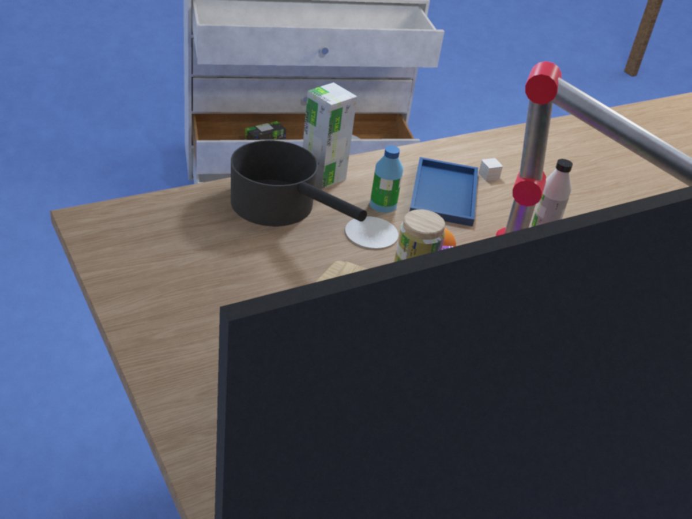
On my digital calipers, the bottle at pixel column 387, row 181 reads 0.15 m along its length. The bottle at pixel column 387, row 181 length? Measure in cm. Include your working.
Physical span ~ 15.0 cm (given)
No estimate is needed, so the answer is 15.0 cm.
